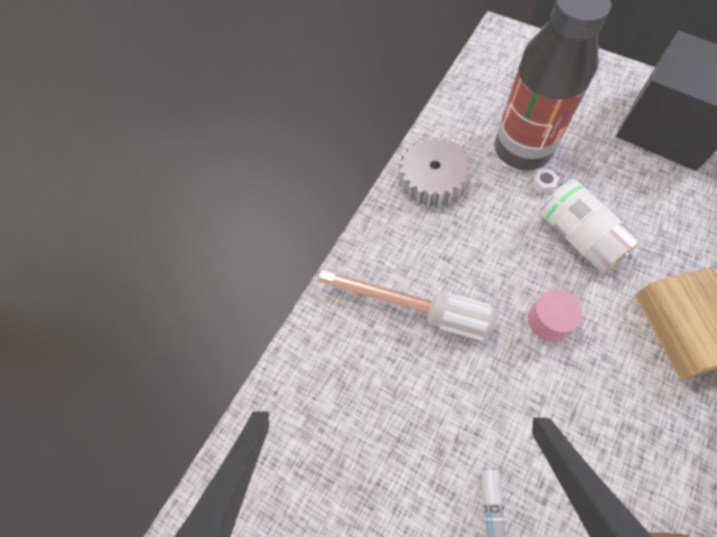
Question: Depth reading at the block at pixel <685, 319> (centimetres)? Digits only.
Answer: 31

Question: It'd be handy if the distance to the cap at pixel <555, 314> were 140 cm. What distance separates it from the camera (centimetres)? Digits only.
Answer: 32

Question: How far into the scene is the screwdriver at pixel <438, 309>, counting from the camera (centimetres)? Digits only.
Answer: 32

